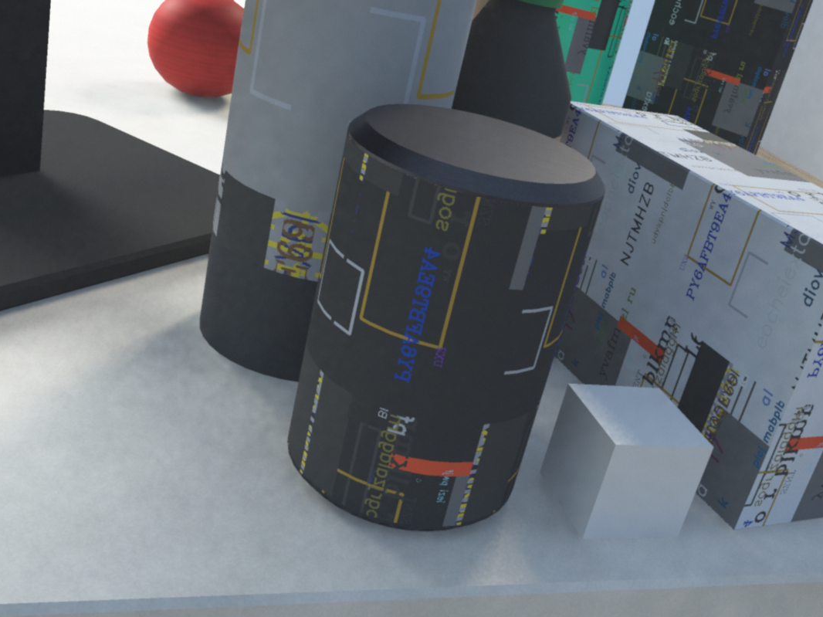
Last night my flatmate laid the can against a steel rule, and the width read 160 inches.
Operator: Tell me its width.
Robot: Roughly 2.8 inches. The 160 inches figure must have the wrong number or unit.
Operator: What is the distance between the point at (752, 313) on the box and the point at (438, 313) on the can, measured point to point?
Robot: around 4.8 inches
